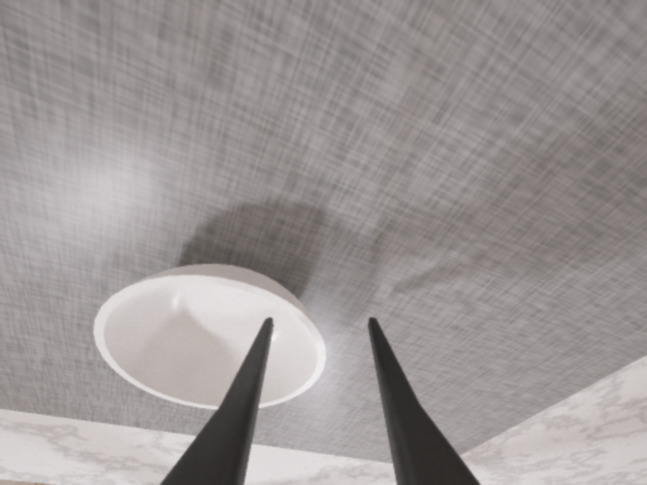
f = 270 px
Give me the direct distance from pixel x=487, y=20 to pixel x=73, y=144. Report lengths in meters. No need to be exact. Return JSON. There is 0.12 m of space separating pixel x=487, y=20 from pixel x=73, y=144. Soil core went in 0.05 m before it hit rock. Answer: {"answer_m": 0.12}
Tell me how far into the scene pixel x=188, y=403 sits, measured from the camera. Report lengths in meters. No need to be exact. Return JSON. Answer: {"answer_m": 0.12}
